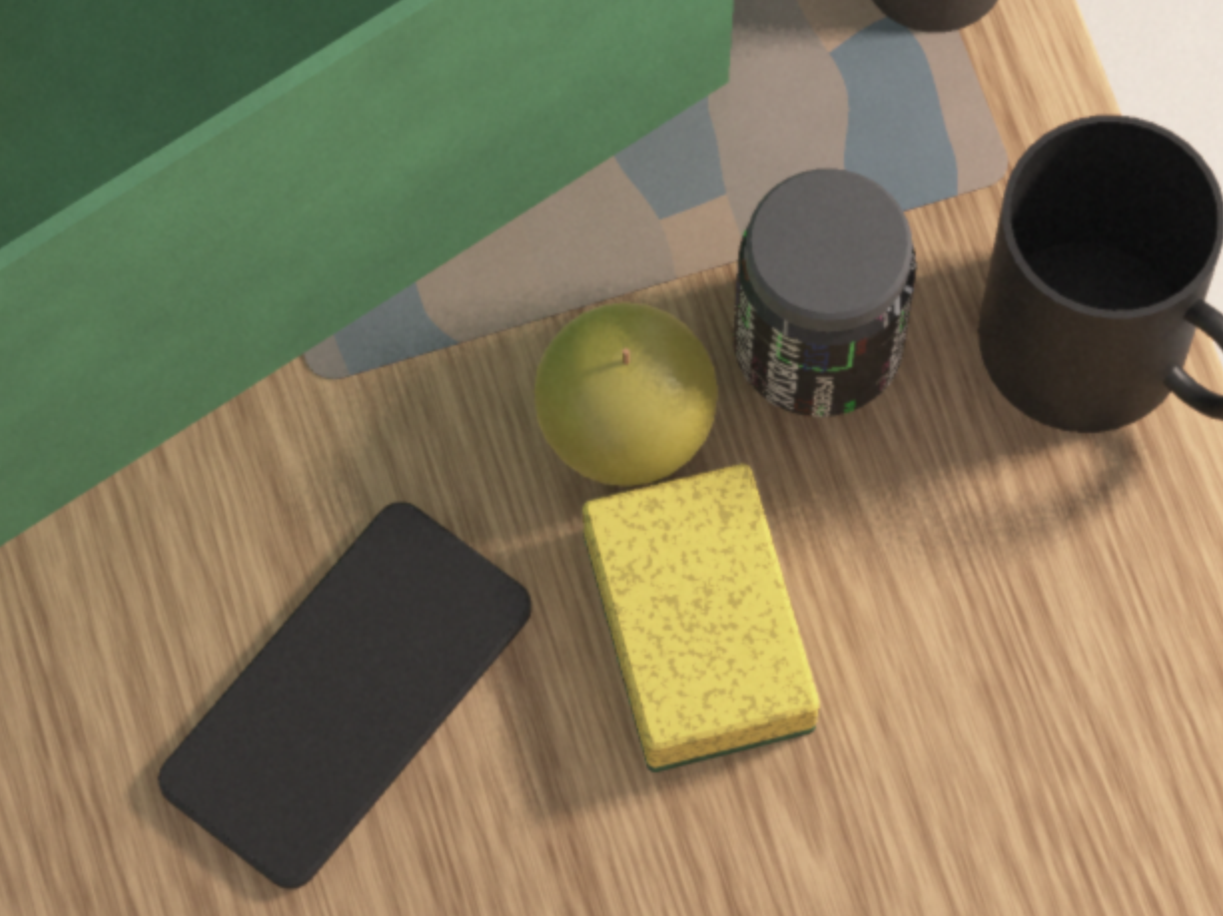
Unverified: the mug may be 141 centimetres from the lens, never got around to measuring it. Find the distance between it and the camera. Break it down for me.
Real span ≈ 8.8 cm
Edges: (987, 284), (1215, 263)
Span in the image = sqrt((1215 - 987)^2 + (284 - 263)^2) = 229 px
Focal length ≈ 4280 px
Distance = focal length * real span / span in the image = 4280 * 8.8 / 229 = 164.5 cm
